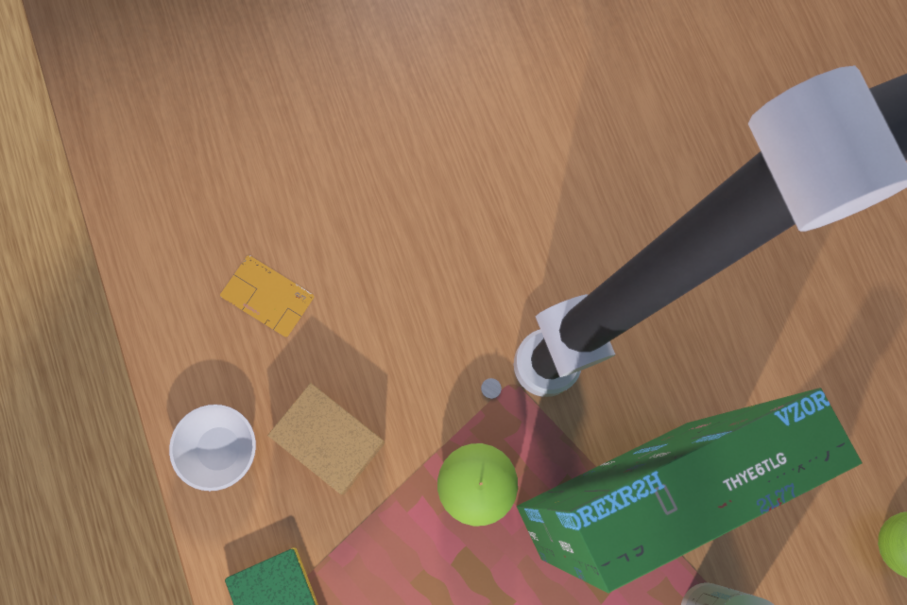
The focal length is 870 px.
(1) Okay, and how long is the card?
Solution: 8.5 cm
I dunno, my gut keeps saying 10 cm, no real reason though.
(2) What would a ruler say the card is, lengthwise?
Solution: 8.5 cm
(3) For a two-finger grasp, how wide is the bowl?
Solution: 8.4 cm
